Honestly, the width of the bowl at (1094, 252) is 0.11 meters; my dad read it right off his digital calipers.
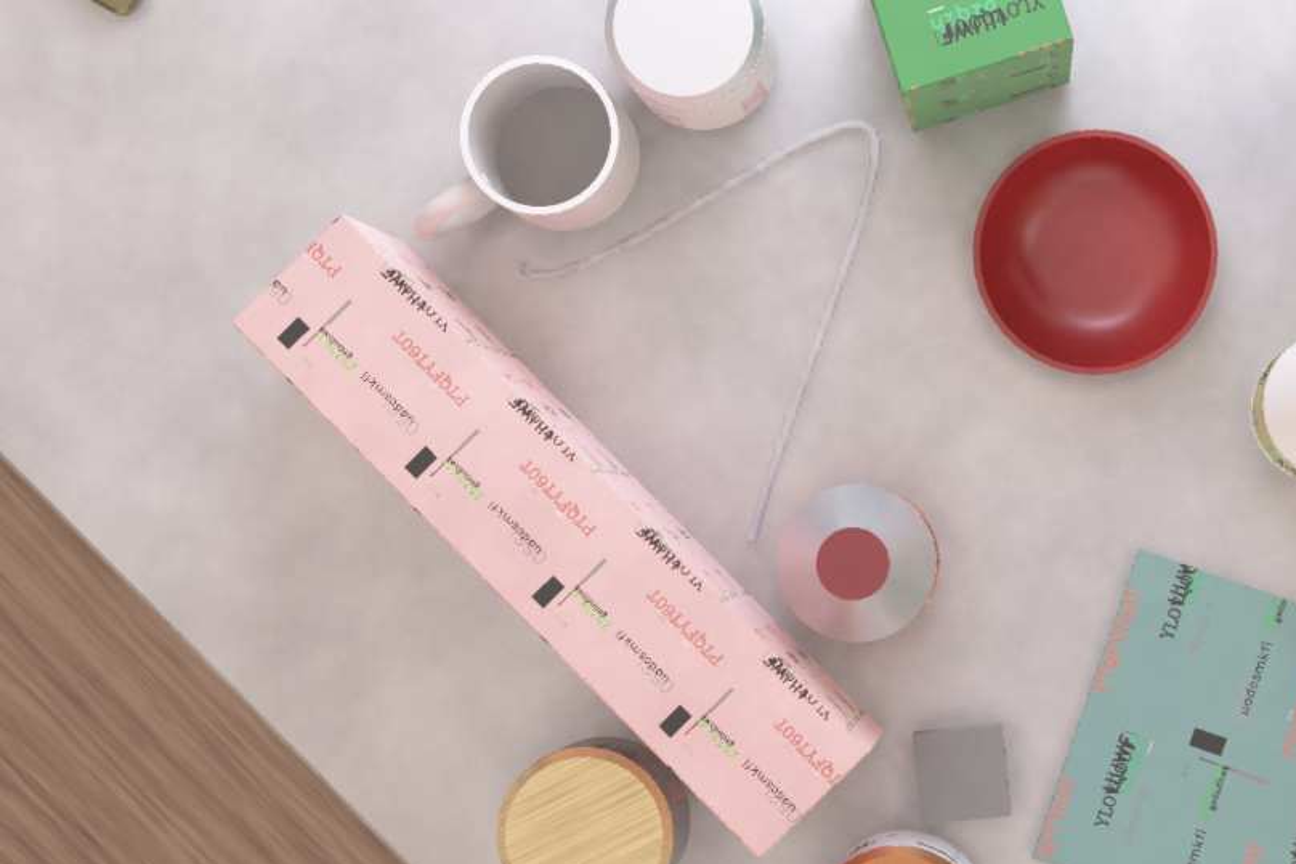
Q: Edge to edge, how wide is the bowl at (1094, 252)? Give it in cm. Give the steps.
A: Real size = 11.0 cm (your figure)
Answer: 11.0 cm
